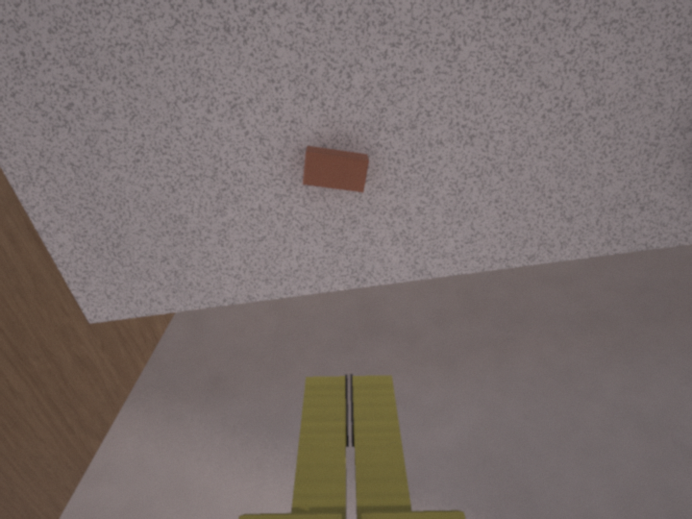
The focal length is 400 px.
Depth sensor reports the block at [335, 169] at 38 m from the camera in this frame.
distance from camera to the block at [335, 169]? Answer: It looks closer to 38.5cm, so I'd double-check that 38 m.
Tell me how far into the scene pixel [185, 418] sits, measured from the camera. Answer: around 52.4cm
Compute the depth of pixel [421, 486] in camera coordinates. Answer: around 40.5cm
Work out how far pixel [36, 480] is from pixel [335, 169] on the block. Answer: around 259.9cm
